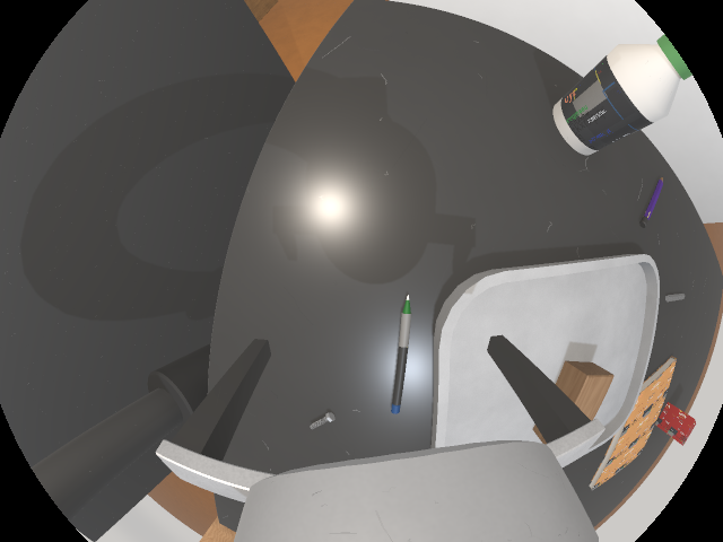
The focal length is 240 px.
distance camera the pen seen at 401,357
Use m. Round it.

Approx. 0.16 m

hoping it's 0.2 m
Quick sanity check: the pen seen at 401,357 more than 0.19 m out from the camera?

No

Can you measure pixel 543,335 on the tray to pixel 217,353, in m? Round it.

Approx. 0.29 m

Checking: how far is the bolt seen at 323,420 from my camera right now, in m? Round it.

Approx. 0.17 m

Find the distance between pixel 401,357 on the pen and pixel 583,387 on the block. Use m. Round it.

Approx. 0.16 m

